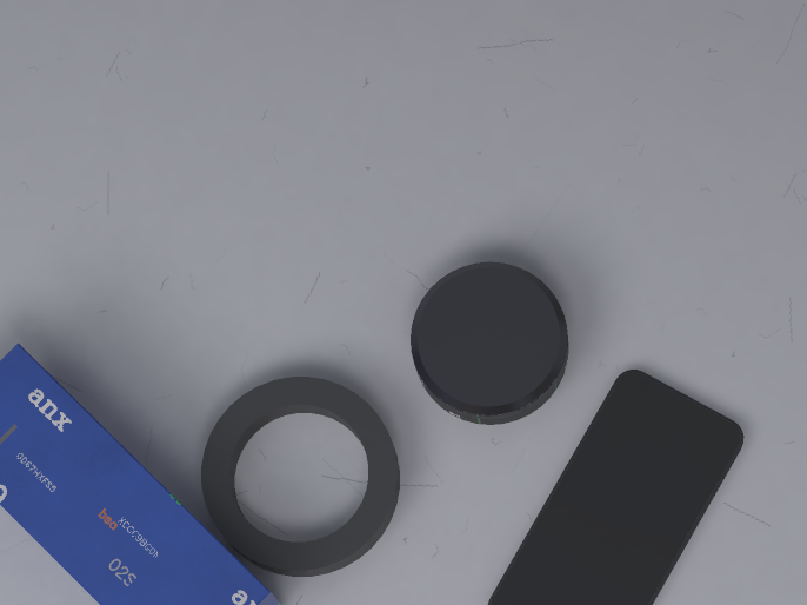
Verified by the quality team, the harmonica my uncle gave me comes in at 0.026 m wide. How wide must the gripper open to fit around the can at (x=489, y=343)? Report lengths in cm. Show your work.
Distance from the camera ≈ 175.6 cm
Opposite edges: (411, 343), (567, 343)
Apparent size = 567 - 411 = 156 px
Focal length ≈ 3250 px
True size = distance from the camera × apparent size / focal length = 175.6 × 156 / 3250 = 8.4 cm
